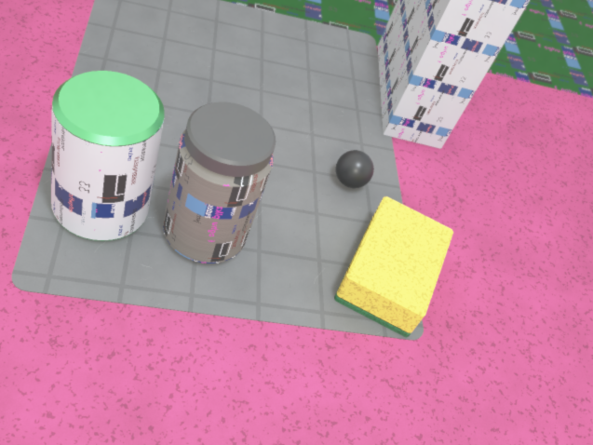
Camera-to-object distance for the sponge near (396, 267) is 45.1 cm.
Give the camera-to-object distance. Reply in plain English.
The distance between the lens and the sponge near (396, 267) is 45.1 cm.

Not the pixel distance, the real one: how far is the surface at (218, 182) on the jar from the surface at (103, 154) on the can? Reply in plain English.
Taking depth into account, the surface at (218, 182) on the jar and the surface at (103, 154) on the can are 6.4 cm apart.

